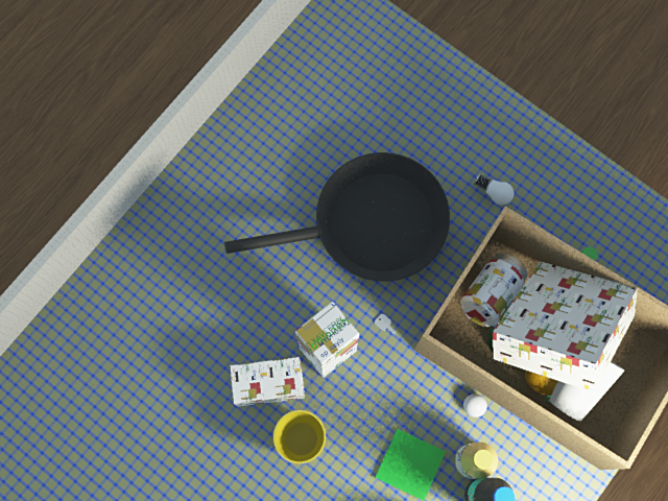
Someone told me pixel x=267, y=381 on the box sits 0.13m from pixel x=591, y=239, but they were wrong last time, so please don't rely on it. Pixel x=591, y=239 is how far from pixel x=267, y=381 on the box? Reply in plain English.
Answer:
A straight line from pixel x=267, y=381 on the box to pixel x=591, y=239 would be 0.64m long.
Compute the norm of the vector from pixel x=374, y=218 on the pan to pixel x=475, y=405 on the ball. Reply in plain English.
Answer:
The segment joining pixel x=374, y=218 on the pan and pixel x=475, y=405 on the ball has a length of 0.38m.
